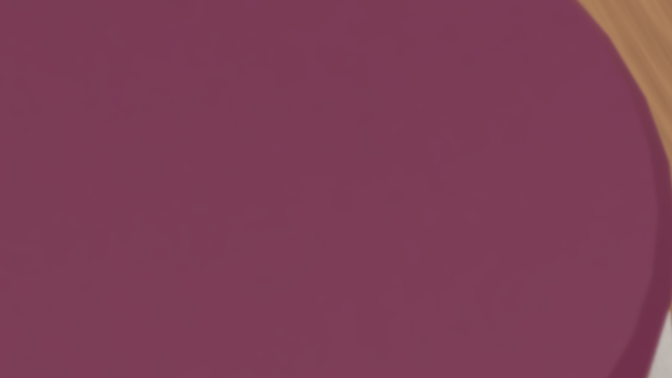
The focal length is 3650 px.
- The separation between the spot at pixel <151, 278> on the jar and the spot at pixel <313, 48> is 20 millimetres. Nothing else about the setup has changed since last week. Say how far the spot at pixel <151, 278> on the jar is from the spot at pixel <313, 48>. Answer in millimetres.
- It comes to 20 millimetres.
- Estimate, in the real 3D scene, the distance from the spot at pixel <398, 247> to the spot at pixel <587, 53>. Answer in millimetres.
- It comes to 19 millimetres.
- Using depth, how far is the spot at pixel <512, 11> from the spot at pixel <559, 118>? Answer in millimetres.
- 9 millimetres
